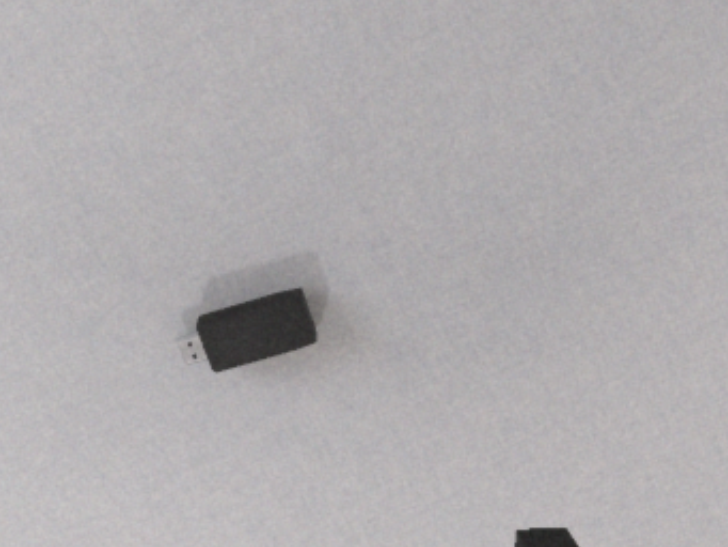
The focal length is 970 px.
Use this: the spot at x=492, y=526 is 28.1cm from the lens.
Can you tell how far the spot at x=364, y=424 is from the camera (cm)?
26.7
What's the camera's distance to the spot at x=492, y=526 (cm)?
28.1
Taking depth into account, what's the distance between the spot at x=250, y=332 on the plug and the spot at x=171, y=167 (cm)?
4.6
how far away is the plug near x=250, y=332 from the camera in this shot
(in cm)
24.7
